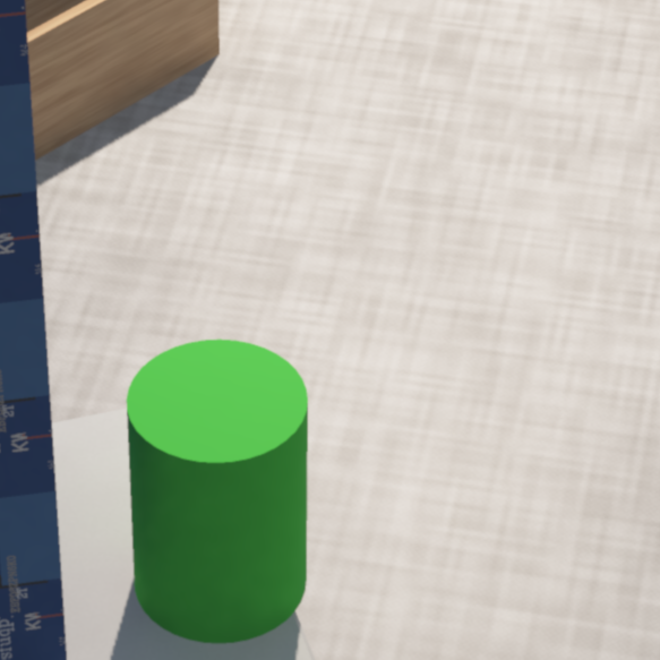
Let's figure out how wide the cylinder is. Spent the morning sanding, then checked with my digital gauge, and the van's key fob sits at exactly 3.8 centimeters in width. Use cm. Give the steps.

Depth ≈ 66.6 cm
Edge pixels: (130, 491), (306, 491)
Size in the image = 306 − 130 = 176 px
Focal length ≈ 3140 px
True size = depth × size in the image ÷ focal length = 66.6 × 176 ÷ 3140 = 3.7 cm
